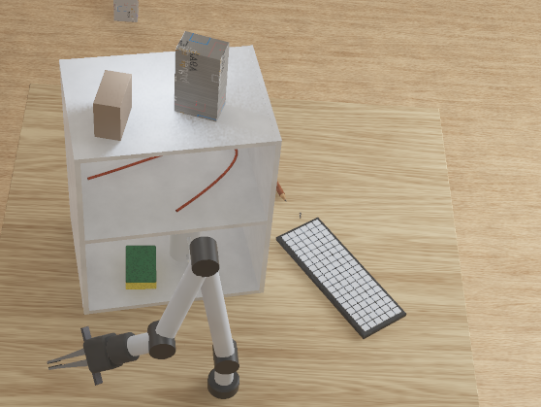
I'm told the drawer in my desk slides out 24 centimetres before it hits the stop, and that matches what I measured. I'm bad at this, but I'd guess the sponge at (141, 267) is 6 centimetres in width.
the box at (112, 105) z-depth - 234 centimetres.
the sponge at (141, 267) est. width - 7 centimetres.
